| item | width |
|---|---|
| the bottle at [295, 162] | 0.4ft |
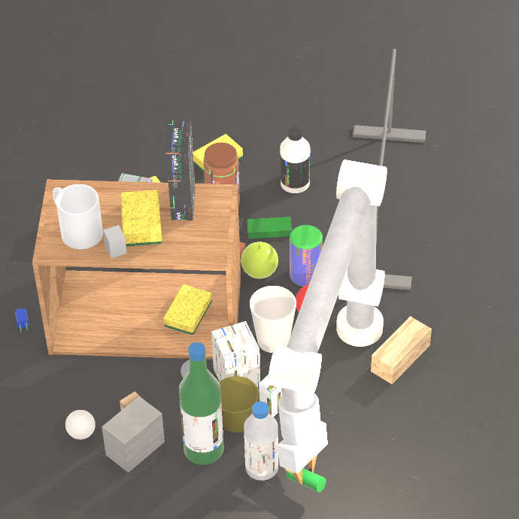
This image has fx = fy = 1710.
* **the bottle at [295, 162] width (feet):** 0.4
